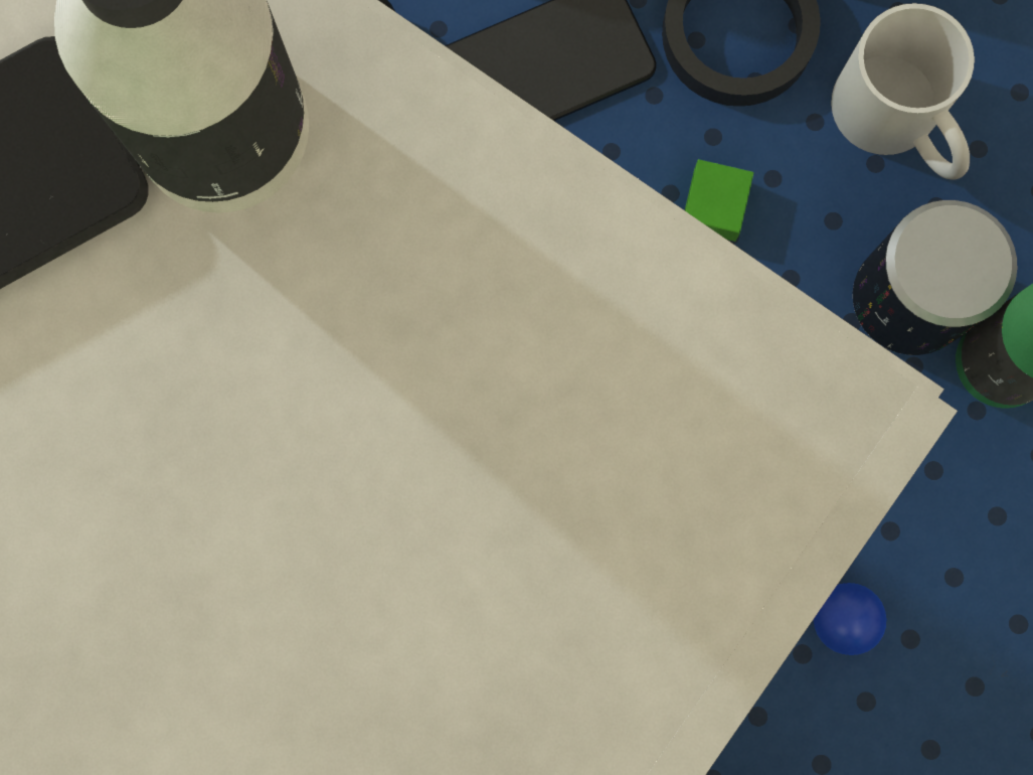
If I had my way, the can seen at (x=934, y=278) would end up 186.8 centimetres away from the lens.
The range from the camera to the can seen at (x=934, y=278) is 99.8 centimetres.
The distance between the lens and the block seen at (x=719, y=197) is 110 centimetres.
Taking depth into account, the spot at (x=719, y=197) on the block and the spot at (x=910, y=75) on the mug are 15.4 centimetres apart.
